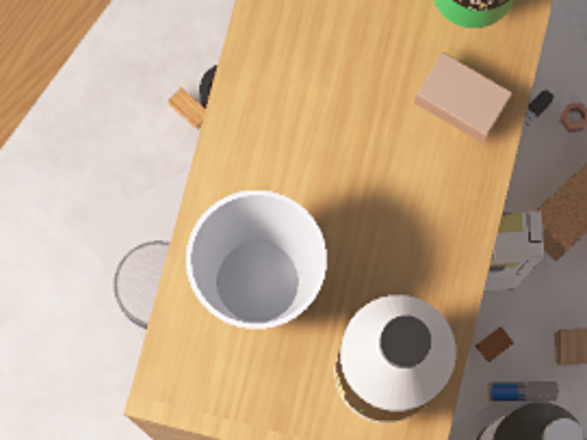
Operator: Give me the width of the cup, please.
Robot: 9 cm.
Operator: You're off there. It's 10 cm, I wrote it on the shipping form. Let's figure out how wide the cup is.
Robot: 10 cm.
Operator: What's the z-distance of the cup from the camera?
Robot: 128 cm.
